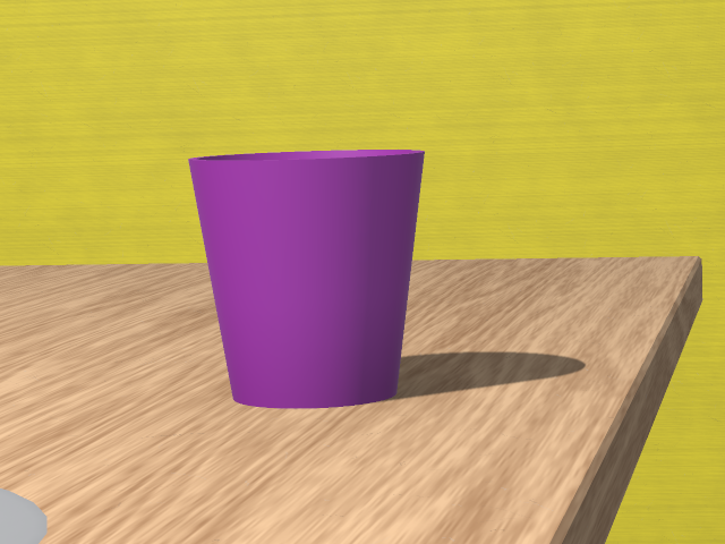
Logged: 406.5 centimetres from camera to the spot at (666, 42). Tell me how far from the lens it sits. 406.5 centimetres.
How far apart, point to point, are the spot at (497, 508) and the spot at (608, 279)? About 77.9 centimetres.
